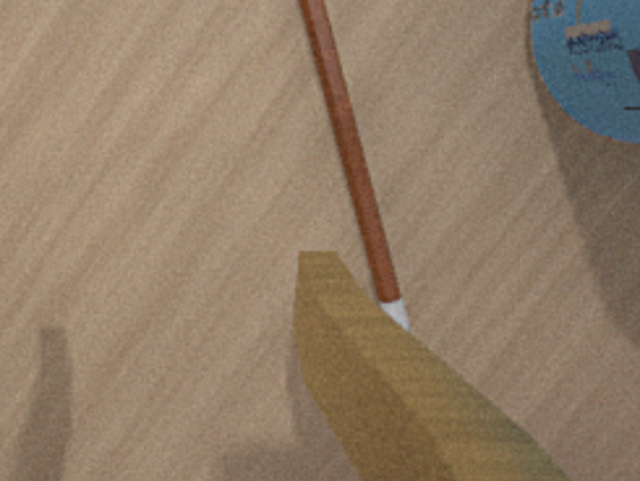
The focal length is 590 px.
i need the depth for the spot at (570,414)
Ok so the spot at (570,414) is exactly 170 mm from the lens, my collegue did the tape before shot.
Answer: Along the camera's viewing axis, the spot at (570,414) is 170 mm out.
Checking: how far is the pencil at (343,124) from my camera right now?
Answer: The z-distance from the camera to the pencil at (343,124) is 134 mm.
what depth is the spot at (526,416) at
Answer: The distance between the lens and the spot at (526,416) is 168 mm.
